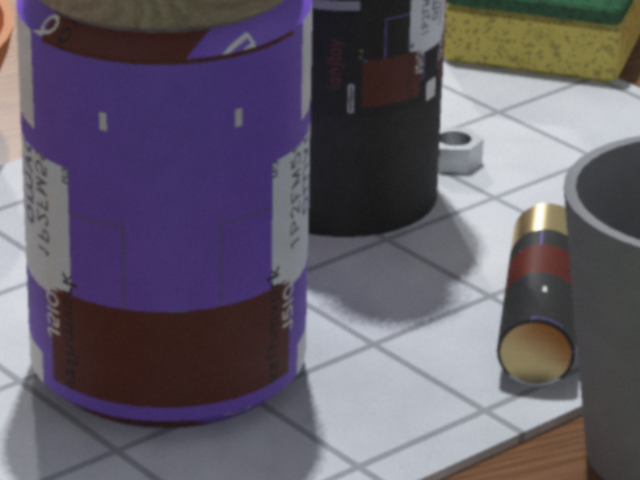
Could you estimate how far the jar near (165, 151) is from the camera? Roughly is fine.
0.64 meters.
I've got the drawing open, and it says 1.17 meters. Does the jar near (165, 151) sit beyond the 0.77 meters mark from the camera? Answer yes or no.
Yes
